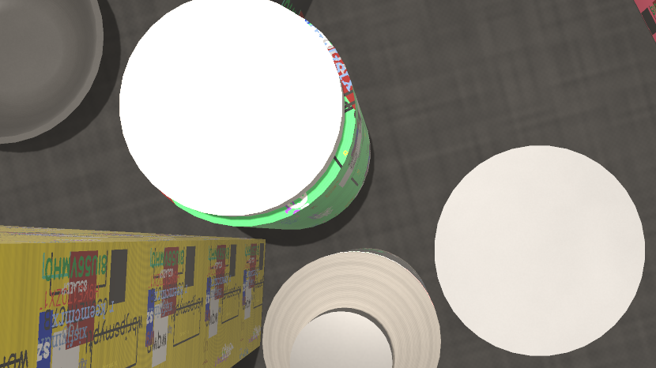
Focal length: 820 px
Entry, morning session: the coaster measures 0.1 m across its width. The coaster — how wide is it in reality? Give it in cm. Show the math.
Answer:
Physical size ≈ 10.0 cm (from the question)
So the width is 10.0 cm.
